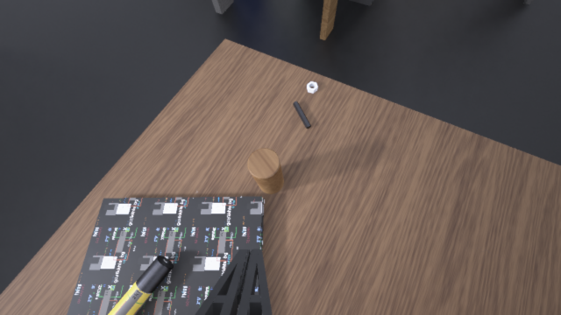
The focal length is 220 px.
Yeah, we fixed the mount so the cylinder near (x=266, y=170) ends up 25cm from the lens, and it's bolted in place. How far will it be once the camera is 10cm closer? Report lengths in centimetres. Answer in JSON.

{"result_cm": 15}

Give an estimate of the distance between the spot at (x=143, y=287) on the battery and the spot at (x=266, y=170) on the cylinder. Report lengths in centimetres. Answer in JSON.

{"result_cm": 19.8}

